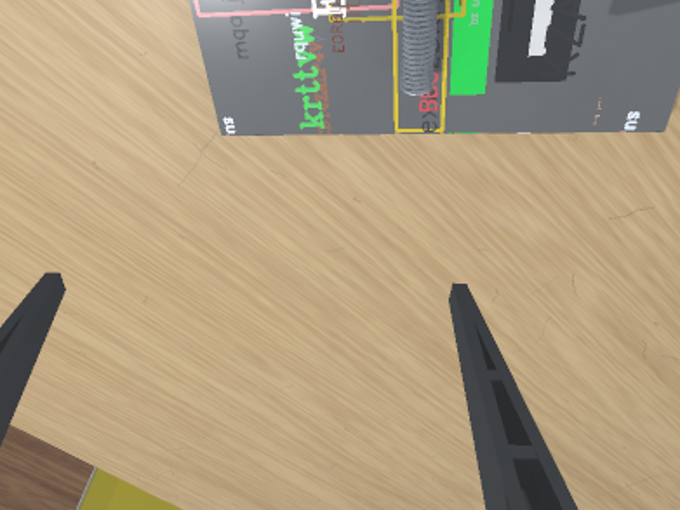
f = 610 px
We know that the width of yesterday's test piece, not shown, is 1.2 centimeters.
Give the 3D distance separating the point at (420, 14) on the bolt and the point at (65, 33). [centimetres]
Approx. 15 centimeters.

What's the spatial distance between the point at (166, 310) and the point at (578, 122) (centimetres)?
Approx. 25.2 centimeters.

